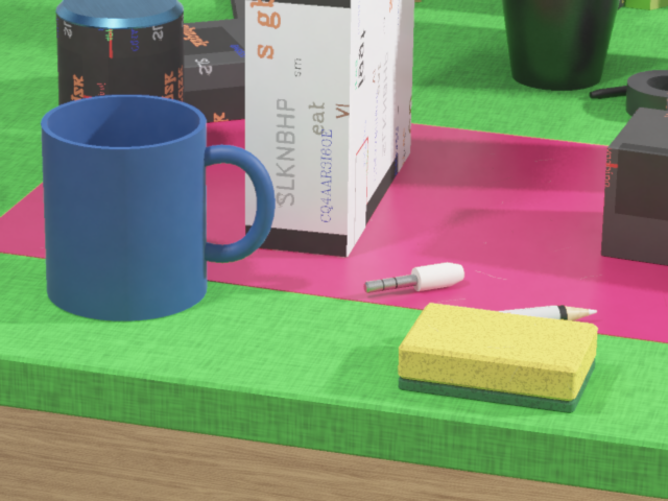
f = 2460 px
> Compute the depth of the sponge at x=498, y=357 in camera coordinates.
118.9cm
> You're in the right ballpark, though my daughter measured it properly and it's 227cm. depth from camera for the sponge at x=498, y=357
227cm
